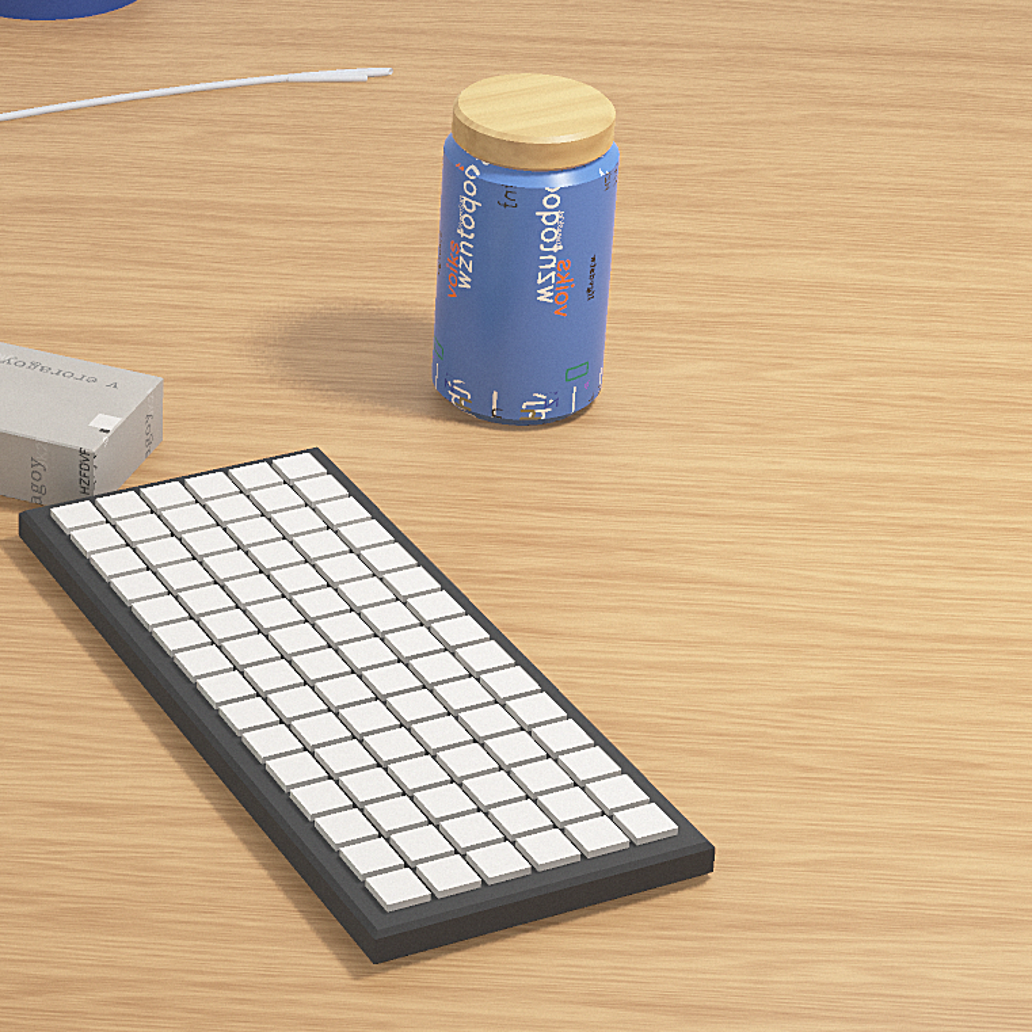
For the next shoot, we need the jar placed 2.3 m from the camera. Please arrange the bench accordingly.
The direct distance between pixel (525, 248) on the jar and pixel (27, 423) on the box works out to 0.21 m.
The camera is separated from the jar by 1.57 m.
